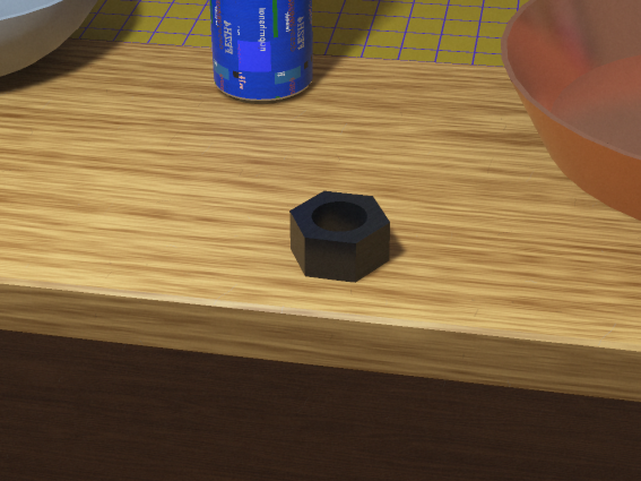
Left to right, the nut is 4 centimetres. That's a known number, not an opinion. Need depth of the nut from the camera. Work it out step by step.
Actual size ≈ 4.0 cm, as given
Edges: (291, 237), (389, 237)
Apparent size = 389 - 291 = 98 px
Focal length ≈ 1380 px
Distance from the camera = focal length * actual size / apparent size = 1380 * 4.0 / 98 = 56.3 cm
